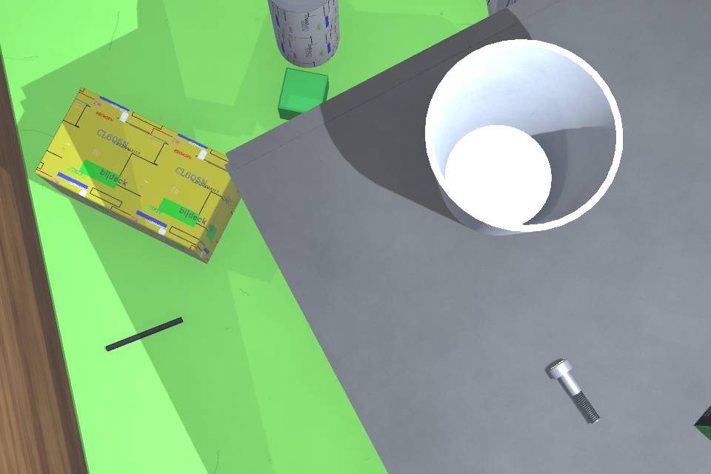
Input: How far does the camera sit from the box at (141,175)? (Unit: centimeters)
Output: The scene depth at the box at (141,175) is 81 centimeters.
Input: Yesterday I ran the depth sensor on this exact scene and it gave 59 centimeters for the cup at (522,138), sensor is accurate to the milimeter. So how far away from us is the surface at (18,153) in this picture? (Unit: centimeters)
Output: The depth of the surface at (18,153) is 98 centimeters.
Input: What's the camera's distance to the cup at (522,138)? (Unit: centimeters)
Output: The cup at (522,138) is at a depth of 59 centimeters.
